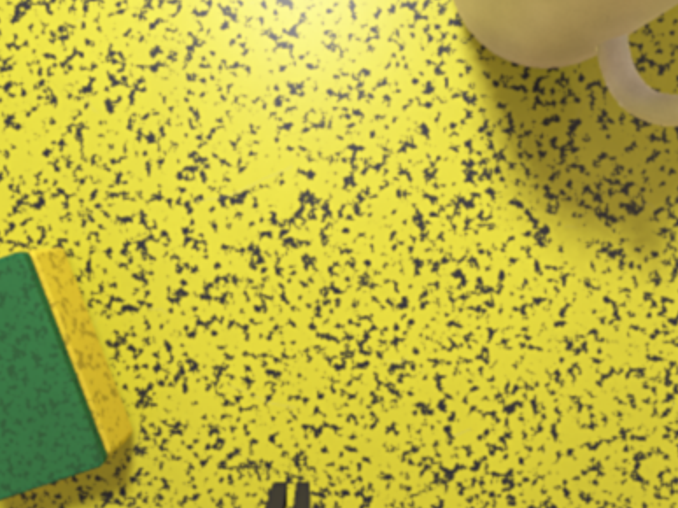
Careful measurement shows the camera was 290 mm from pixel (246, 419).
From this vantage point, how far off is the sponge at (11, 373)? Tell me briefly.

Depth: 246 mm.

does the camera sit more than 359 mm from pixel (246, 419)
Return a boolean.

False

